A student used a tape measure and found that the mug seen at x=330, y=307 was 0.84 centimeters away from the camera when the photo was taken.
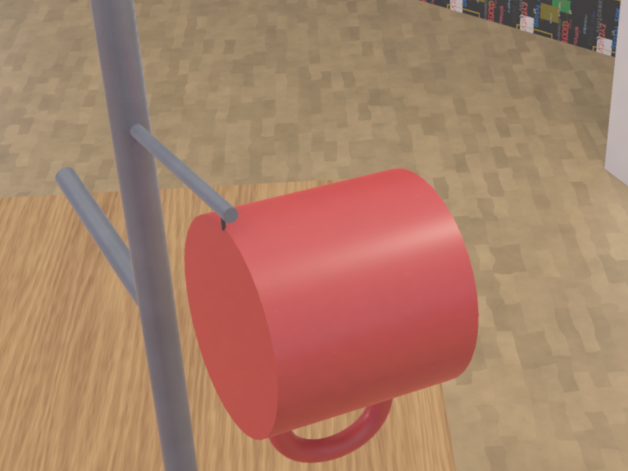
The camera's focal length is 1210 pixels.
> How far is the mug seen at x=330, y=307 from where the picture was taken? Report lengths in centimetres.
Roughly 41.8 centimeters. The 0.84 centimeters figure must have the wrong number or unit.
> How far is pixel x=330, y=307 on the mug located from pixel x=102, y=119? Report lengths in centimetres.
approx 246.4 centimeters
